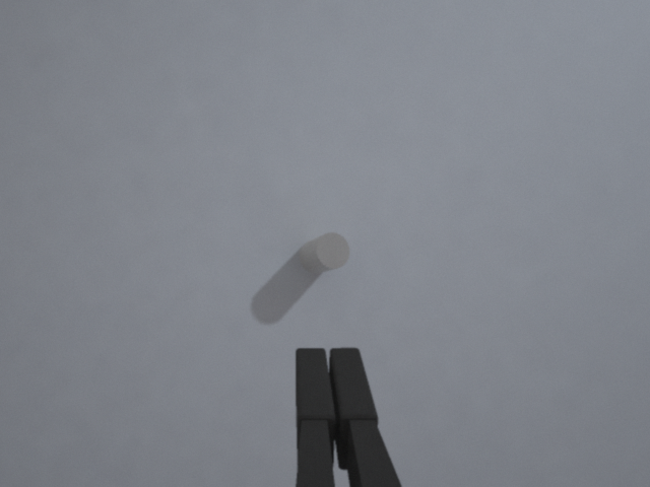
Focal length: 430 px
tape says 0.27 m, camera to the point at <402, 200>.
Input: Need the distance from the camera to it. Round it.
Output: 0.27 m
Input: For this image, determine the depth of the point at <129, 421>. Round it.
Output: roughly 0.19 m
